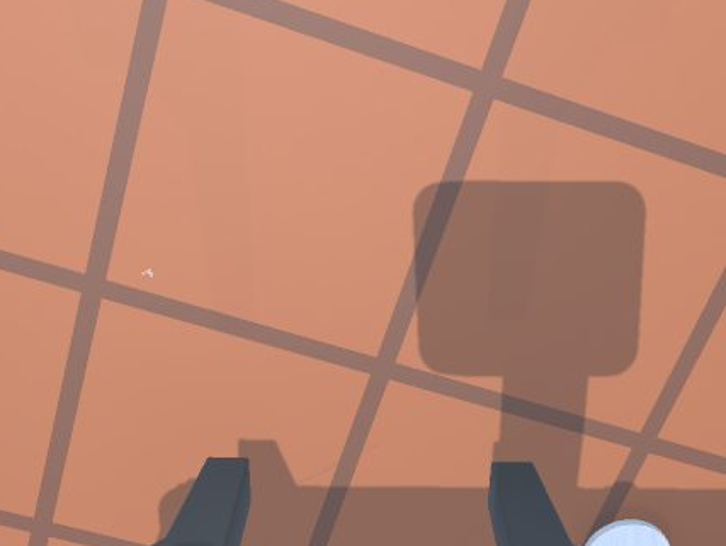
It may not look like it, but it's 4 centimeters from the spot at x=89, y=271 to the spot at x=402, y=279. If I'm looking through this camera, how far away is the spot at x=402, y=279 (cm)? 9.6
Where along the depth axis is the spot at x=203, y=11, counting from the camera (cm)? 8.4
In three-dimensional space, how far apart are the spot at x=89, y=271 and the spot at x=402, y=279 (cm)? 4
